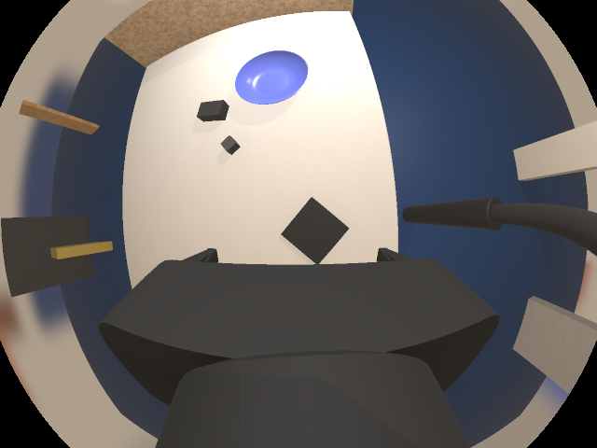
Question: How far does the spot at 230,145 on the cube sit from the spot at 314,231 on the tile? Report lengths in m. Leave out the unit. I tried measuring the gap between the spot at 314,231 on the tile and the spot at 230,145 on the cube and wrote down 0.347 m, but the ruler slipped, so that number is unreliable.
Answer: 0.267

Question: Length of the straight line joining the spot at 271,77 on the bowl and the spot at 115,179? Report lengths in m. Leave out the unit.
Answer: 1.766

